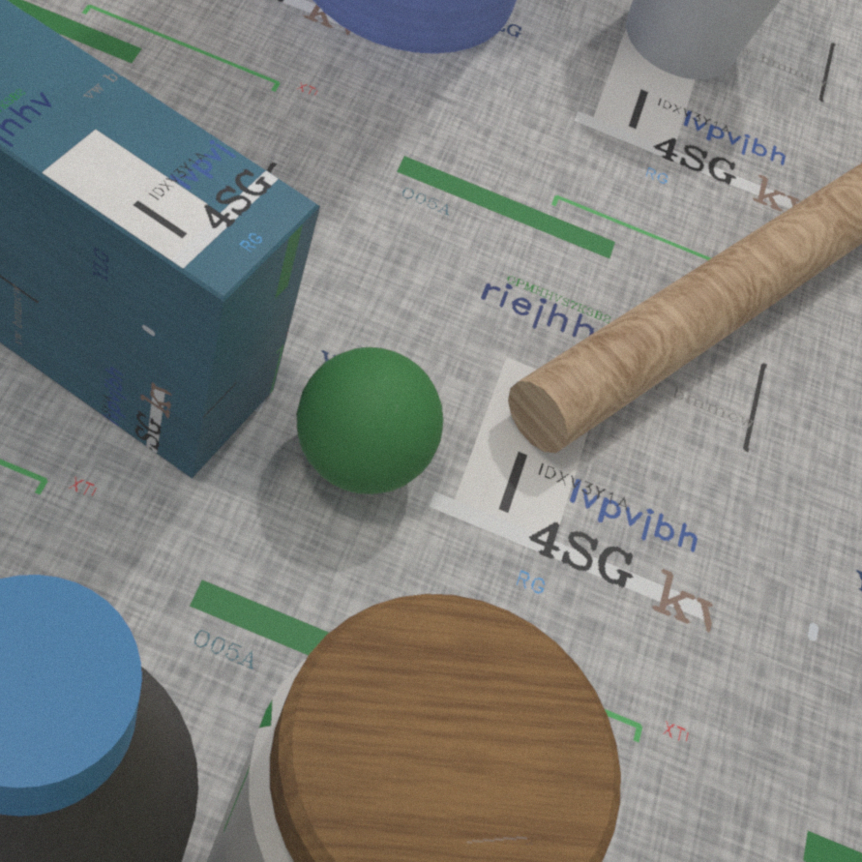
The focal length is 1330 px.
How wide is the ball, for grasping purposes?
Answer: Around 4.1 centimeters, I'd say.
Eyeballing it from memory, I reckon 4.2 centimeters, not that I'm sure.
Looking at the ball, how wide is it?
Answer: roughly 4.1 centimeters
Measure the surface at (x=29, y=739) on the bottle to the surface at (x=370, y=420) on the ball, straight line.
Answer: roughly 19.6 centimeters
